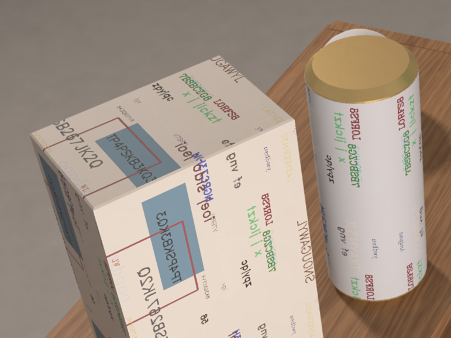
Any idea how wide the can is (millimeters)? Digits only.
51
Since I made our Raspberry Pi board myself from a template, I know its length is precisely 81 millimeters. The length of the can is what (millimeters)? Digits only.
138
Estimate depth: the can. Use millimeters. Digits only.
545
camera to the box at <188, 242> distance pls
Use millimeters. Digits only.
486
